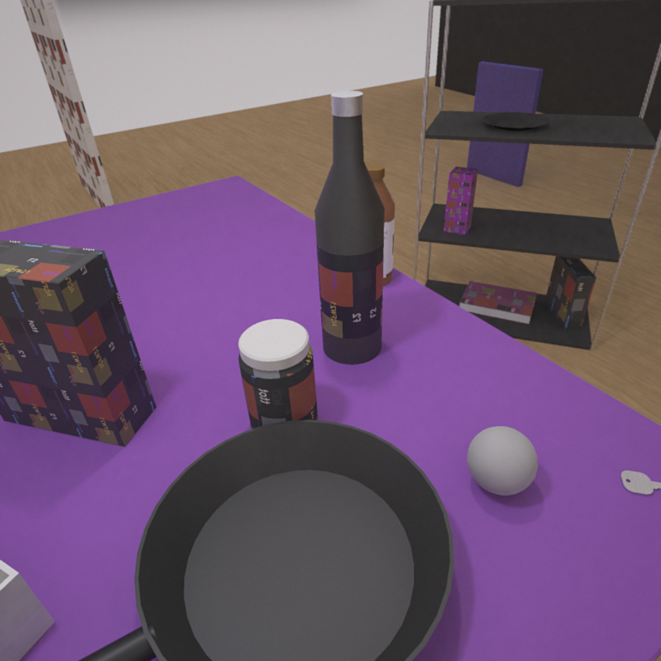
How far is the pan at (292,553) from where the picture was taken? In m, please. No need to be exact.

about 0.42 m

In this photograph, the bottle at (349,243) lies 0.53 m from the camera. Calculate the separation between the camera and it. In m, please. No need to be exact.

0.53 m

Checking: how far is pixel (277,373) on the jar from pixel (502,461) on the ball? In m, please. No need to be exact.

about 0.21 m

